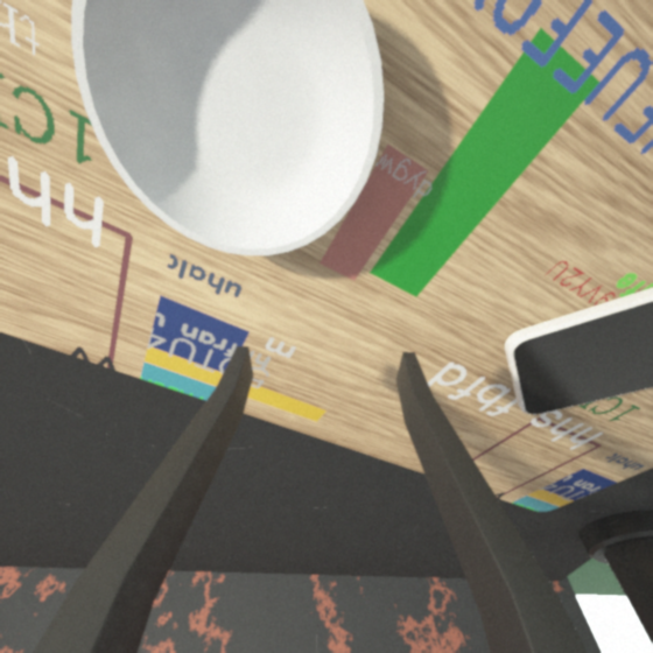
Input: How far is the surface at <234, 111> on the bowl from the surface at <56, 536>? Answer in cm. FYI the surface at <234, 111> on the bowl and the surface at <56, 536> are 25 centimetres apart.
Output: 25 centimetres
